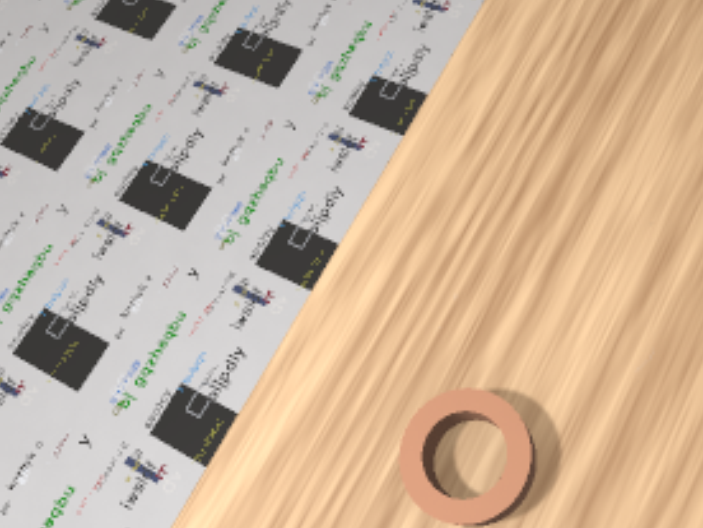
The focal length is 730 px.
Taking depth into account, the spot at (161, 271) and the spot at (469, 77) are 111.7cm apart.
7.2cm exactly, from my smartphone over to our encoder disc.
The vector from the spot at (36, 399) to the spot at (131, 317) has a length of 20.5cm.
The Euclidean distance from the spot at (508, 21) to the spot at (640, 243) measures 13.4cm.
